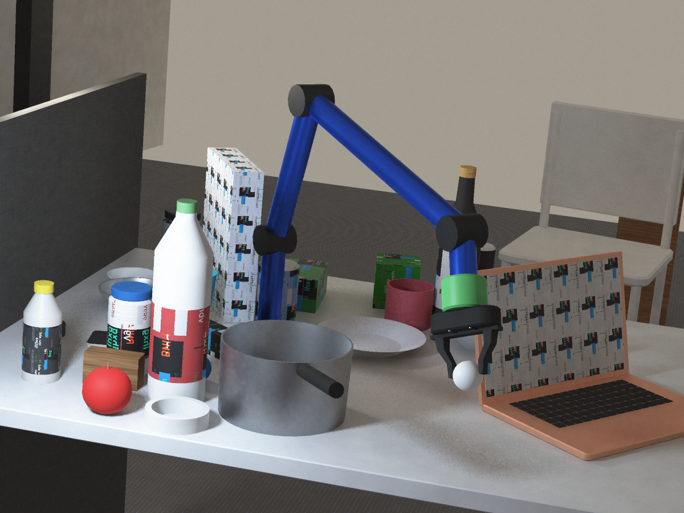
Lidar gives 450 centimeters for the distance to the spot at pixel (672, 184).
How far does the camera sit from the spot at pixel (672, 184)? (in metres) 4.5 m
